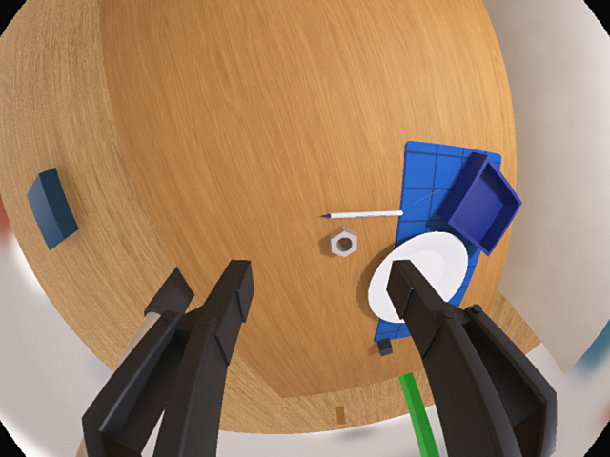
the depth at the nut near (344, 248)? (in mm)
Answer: Approx. 344 mm
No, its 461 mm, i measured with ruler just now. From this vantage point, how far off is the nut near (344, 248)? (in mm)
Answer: 461 mm
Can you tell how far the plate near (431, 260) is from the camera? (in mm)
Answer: Approx. 488 mm
